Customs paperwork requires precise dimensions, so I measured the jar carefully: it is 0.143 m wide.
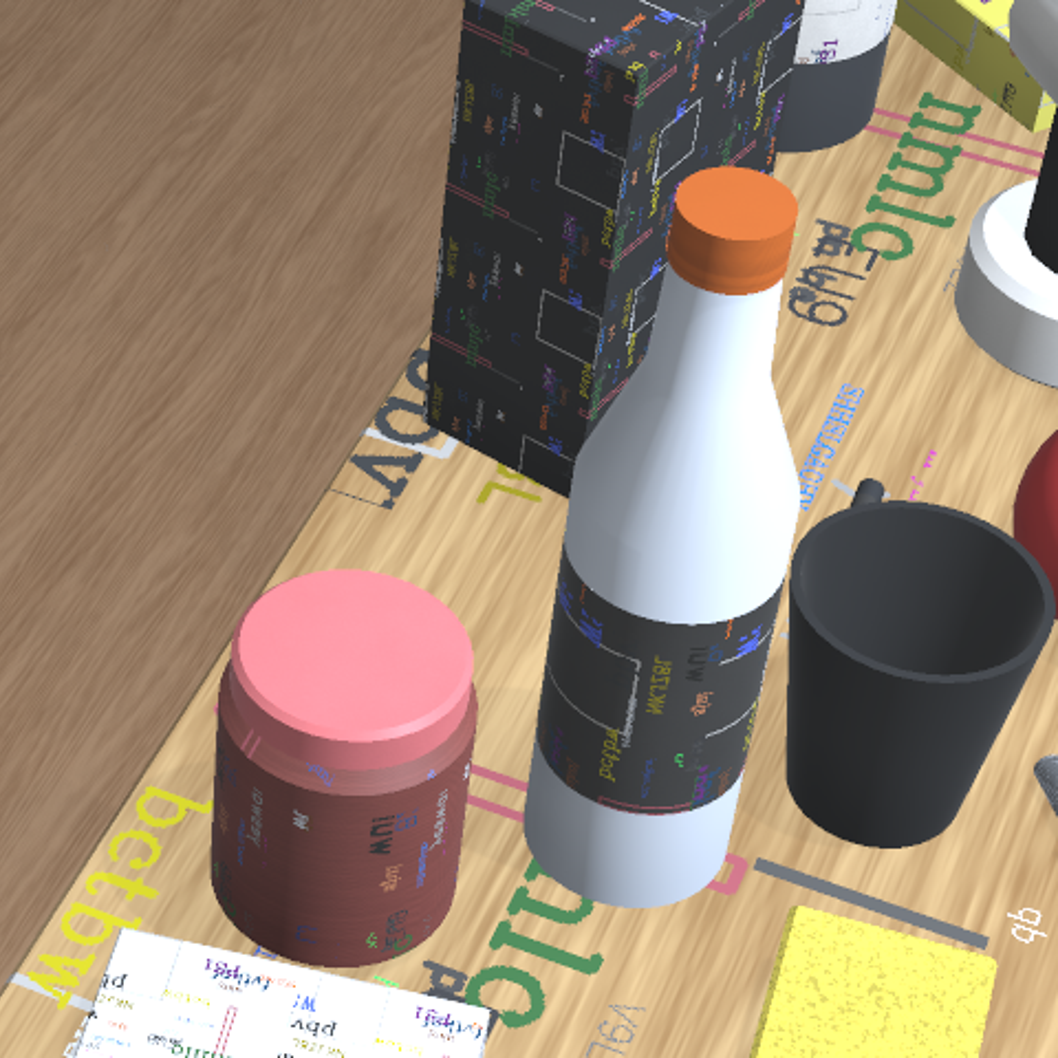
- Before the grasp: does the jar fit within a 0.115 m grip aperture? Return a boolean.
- false
